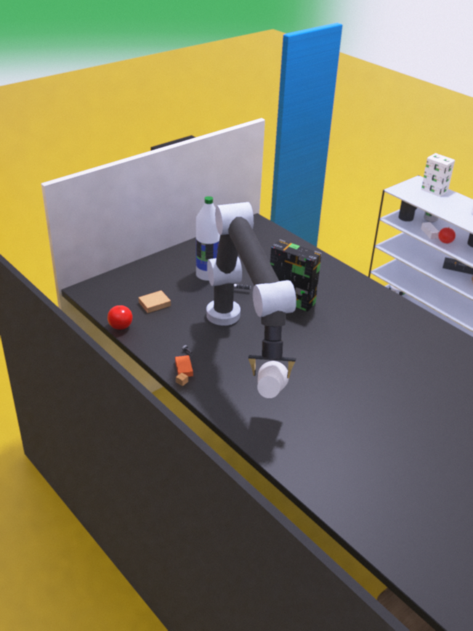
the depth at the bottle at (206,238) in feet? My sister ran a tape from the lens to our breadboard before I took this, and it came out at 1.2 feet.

8.3 feet.

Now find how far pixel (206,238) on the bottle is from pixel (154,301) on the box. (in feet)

0.9 feet.

